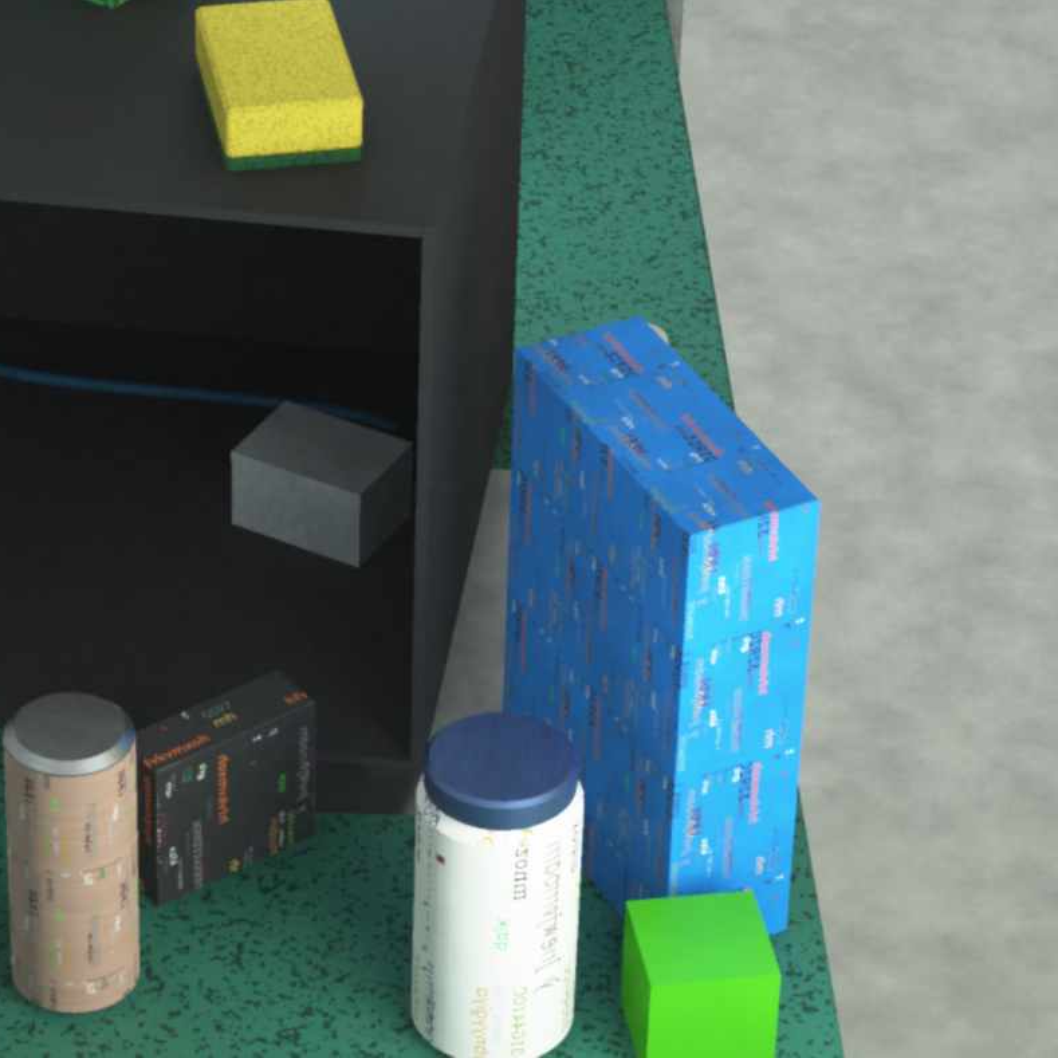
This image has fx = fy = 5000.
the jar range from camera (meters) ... 1.98
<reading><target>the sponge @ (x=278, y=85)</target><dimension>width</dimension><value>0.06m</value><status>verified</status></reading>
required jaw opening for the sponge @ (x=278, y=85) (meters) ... 0.06
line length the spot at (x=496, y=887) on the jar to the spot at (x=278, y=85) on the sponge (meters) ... 0.33
